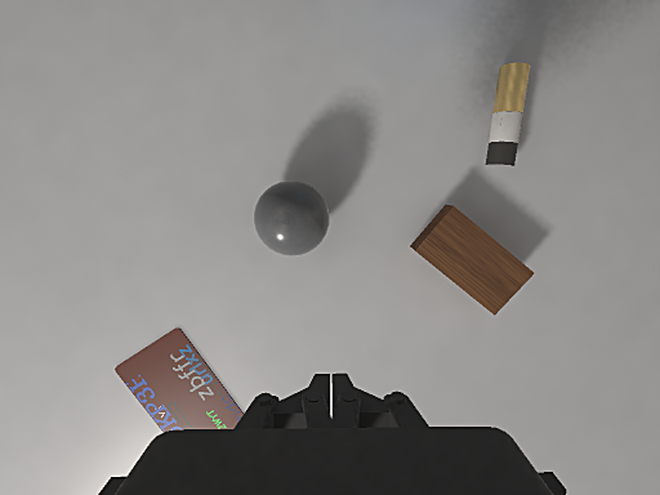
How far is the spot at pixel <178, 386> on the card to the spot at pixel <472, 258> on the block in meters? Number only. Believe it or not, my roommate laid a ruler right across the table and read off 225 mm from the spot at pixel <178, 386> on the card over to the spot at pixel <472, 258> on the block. 0.225
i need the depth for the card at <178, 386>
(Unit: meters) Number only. 0.259
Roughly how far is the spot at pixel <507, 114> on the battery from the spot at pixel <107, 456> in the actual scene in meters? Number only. 0.372
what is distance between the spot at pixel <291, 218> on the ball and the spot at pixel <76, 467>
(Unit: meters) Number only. 0.273
